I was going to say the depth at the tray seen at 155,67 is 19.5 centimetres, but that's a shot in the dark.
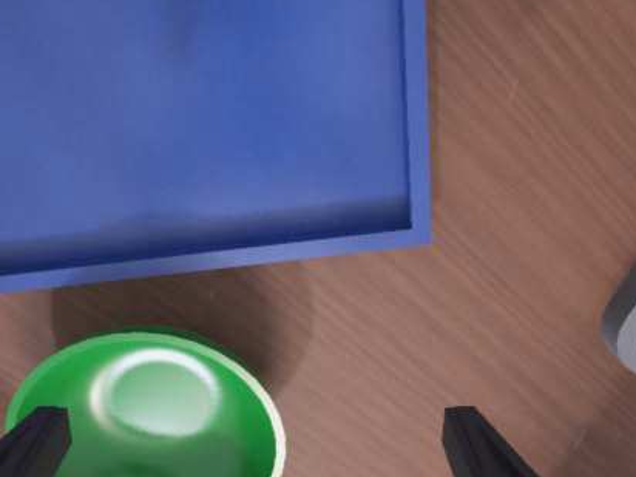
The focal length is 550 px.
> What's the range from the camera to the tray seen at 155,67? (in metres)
0.164
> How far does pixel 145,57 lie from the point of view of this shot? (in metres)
0.162
